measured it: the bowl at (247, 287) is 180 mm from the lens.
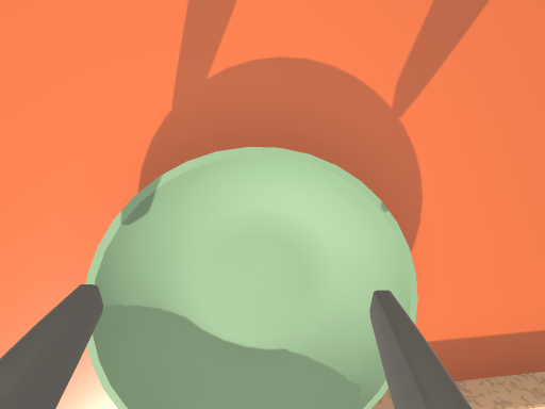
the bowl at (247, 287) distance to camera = 180 mm.
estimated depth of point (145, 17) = 160 mm.
